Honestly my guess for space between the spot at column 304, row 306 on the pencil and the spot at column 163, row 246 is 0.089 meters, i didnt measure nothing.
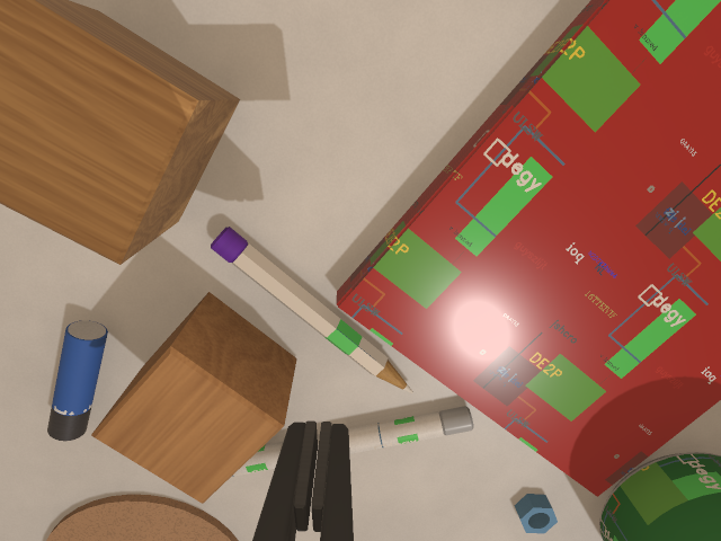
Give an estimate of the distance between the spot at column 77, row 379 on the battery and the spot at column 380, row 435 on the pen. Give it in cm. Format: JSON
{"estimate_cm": 12.3}
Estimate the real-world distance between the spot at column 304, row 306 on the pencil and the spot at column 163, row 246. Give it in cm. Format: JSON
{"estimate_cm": 5.8}
